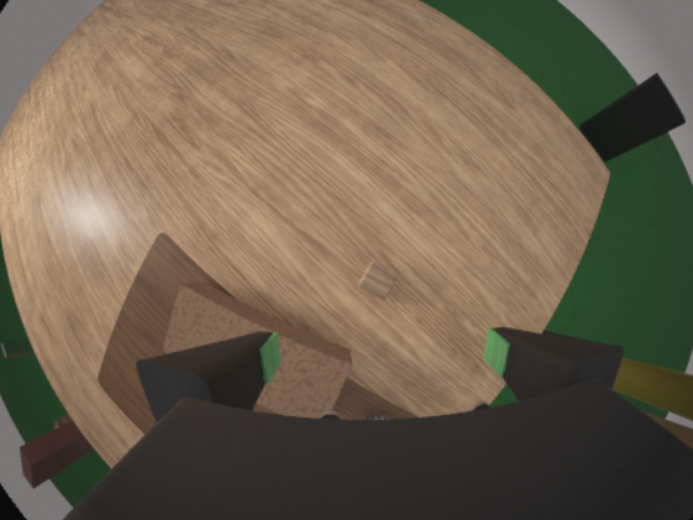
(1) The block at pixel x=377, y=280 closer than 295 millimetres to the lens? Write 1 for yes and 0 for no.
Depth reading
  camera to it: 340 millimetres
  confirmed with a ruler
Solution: 0.
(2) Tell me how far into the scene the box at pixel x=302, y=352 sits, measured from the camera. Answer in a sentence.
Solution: The box at pixel x=302, y=352 has a depth from the camera of 302 millimetres.
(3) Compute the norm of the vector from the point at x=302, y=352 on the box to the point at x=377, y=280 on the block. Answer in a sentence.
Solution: Taking depth into account, the point at x=302, y=352 on the box and the point at x=377, y=280 on the block are 130 millimetres apart.
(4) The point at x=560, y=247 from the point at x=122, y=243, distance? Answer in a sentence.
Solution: The distance from the point at x=560, y=247 to the point at x=122, y=243 is 817 millimetres.
